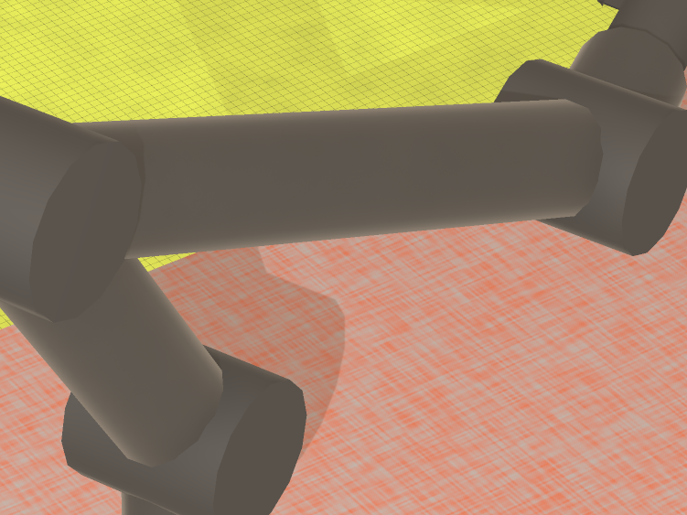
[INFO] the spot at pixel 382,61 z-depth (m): 3.76
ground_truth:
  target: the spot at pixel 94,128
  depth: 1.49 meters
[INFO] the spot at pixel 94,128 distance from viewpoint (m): 1.49
